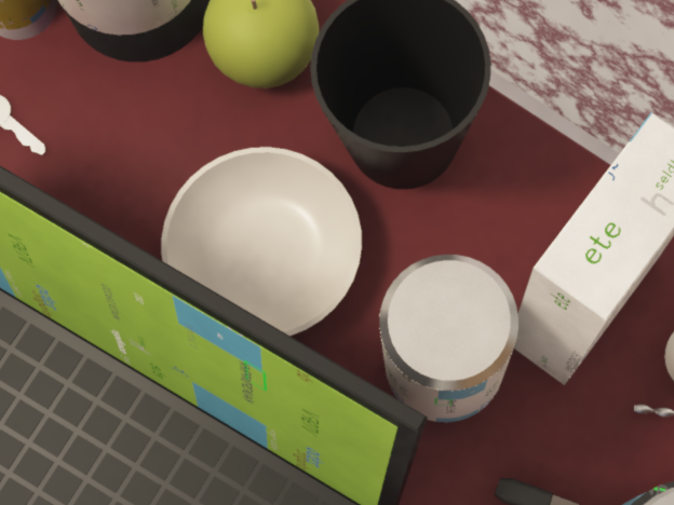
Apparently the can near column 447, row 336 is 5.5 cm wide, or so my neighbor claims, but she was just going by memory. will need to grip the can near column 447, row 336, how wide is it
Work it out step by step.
Depth ≈ 64.4 cm
Edge pixels: (381, 338), (515, 338)
Size in pixels = 515 - 381 = 134 px
Focal length ≈ 1370 px
Physical size = depth * size in pixels / focal length = 64.4 * 134 / 1370 = 6.3 cm
